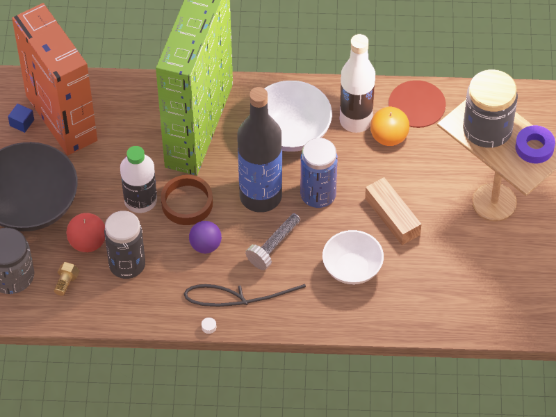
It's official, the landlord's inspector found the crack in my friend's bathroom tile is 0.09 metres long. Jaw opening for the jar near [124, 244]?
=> 0.06 metres
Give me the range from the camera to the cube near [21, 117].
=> 3.71 metres
